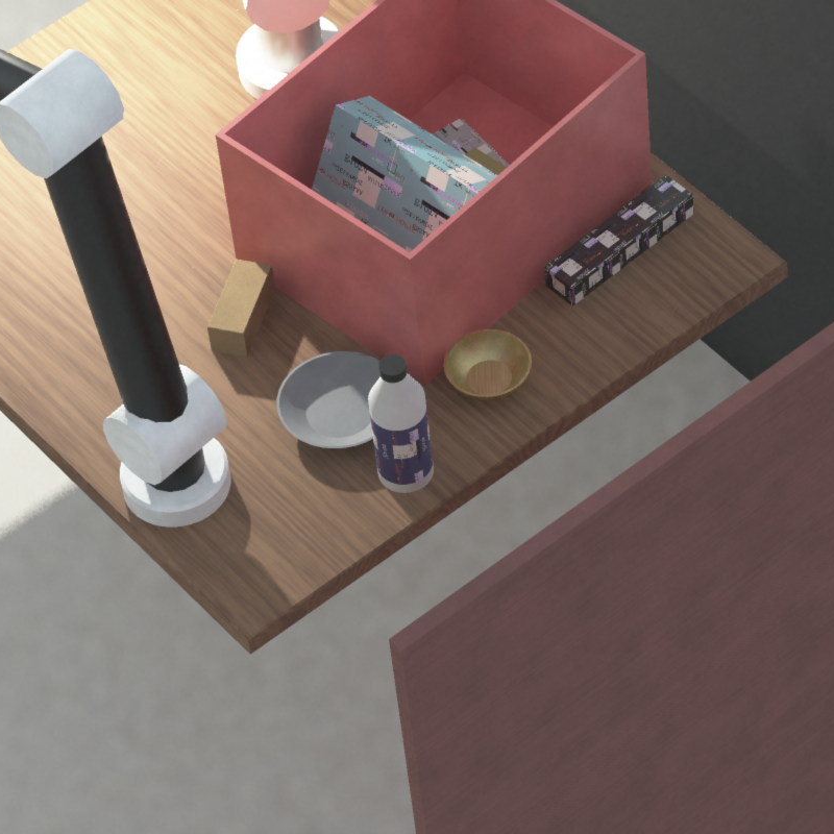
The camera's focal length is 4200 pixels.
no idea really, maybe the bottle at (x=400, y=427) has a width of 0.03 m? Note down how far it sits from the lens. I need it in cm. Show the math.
Actual size ≈ 6.1 cm
Opposite edges: (372, 427), (427, 420)
Size in pixels = √((427 - 372)² + (427 - 420)²) = 55 px
Depth = focal length × actual size / size in pixels = 4200 × 6.1 / 55 = 465.8 cm
